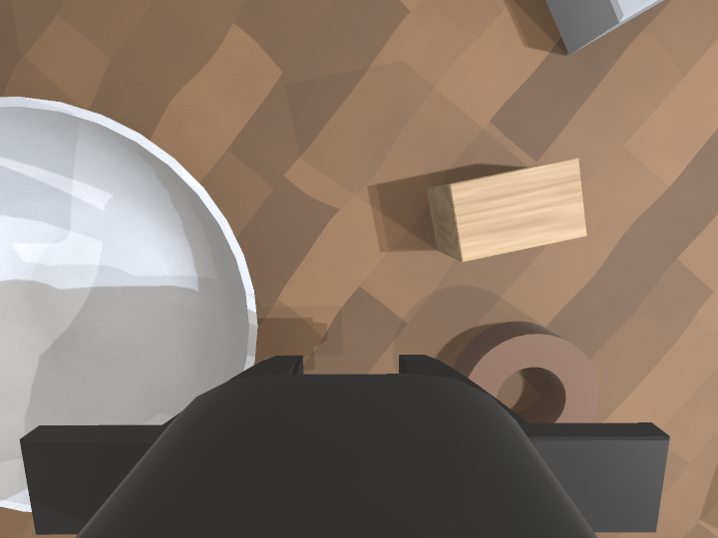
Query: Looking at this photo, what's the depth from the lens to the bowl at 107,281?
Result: 0.177 metres
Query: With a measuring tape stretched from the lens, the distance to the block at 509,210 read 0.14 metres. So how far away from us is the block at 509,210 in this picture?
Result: 0.14 metres
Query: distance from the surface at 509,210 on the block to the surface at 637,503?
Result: 0.09 metres
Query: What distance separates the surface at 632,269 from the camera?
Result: 0.185 metres
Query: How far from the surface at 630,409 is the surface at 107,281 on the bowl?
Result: 0.251 metres
